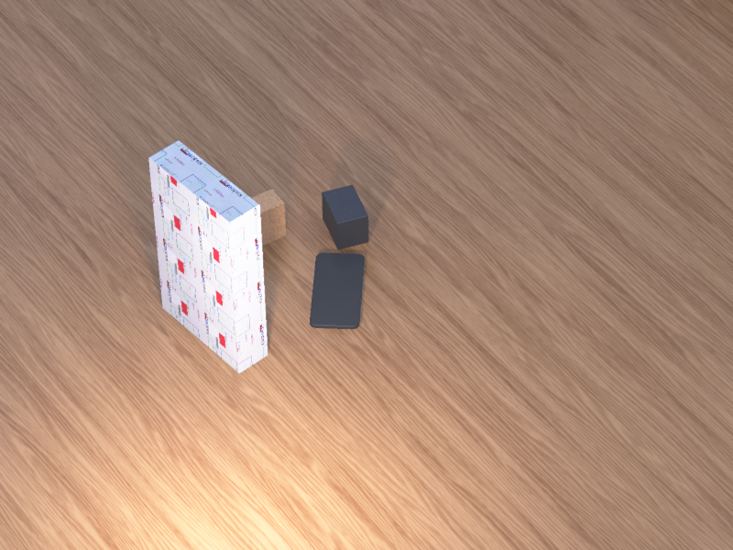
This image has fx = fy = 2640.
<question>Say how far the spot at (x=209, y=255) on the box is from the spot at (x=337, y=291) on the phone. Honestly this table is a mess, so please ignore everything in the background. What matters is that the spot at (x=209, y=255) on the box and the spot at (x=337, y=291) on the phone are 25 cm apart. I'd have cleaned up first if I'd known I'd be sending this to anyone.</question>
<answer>The stated value is 25 cm.</answer>
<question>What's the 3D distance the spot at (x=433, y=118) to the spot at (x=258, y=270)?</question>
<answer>I get 52 cm.</answer>
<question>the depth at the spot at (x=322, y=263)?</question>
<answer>343 cm from the camera.</answer>
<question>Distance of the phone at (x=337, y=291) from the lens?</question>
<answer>That's 339 cm.</answer>
